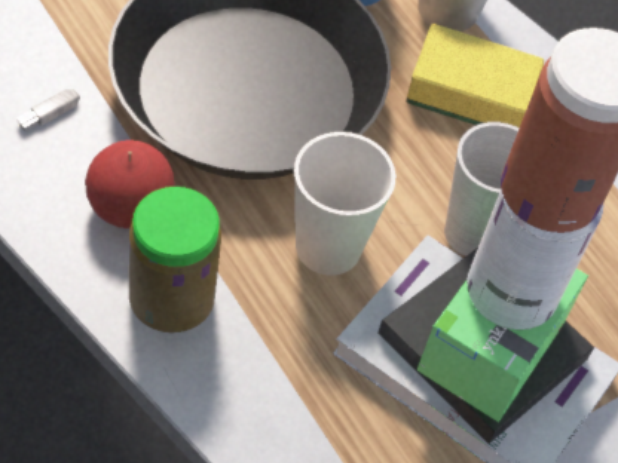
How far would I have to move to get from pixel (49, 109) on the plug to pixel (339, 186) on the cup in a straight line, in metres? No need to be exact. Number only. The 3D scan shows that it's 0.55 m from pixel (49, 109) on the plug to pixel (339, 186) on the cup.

0.55

